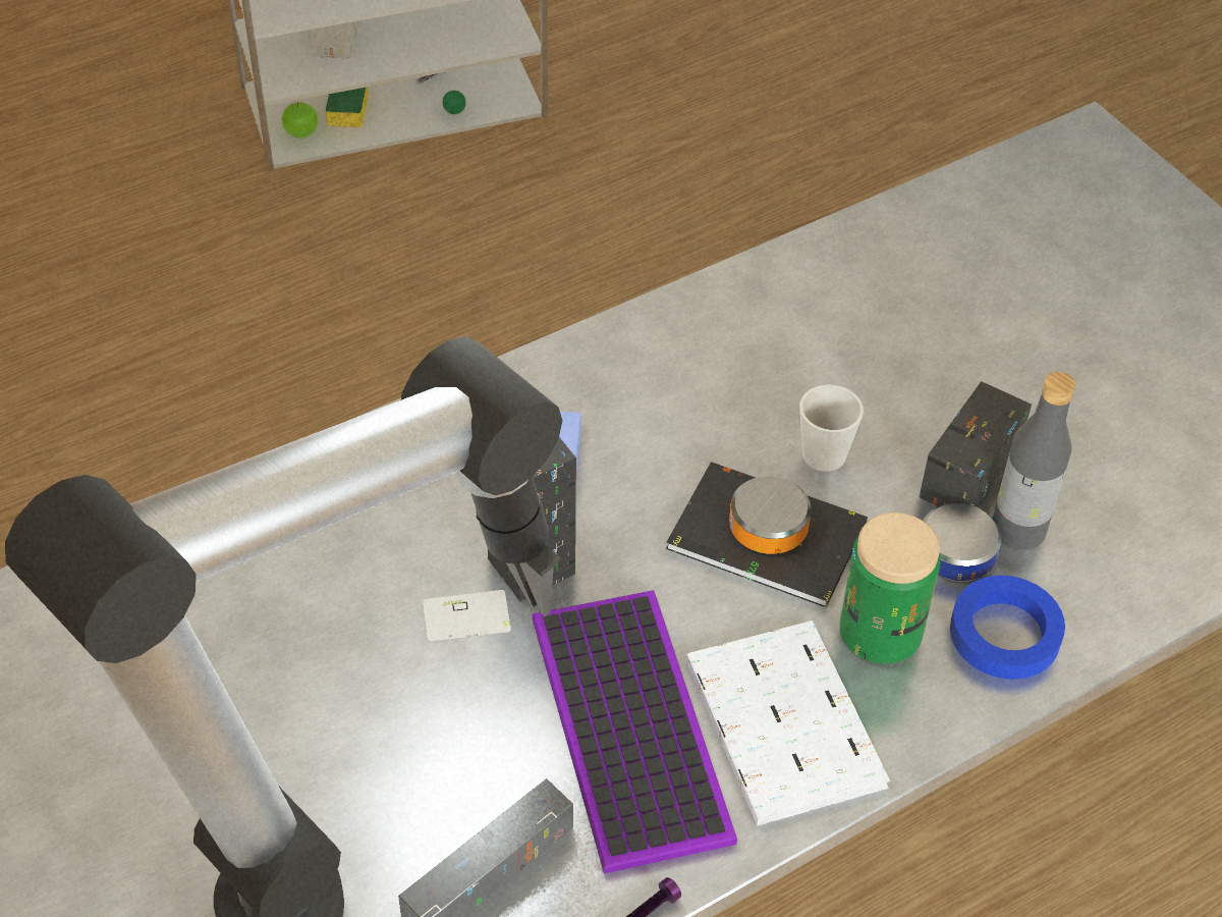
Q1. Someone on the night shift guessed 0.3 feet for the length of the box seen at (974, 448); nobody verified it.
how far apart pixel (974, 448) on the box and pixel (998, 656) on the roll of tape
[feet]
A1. Estimated: 0.8 feet.

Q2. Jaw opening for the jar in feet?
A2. roughly 0.3 feet

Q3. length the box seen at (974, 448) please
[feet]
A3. It measures roughly 0.5 feet.

